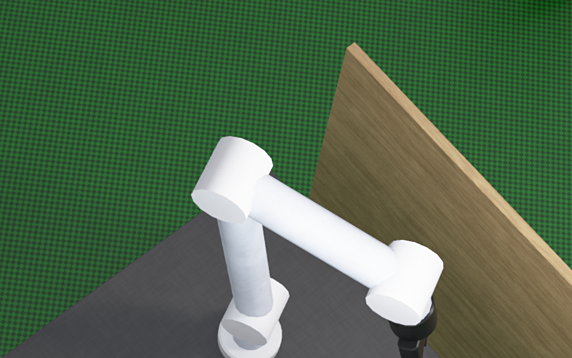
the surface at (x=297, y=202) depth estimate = 2.19 m
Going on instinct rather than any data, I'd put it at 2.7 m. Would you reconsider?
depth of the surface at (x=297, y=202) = 2.19 m
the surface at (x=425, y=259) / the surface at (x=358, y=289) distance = 0.6 m
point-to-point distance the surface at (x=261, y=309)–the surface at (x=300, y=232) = 0.38 m
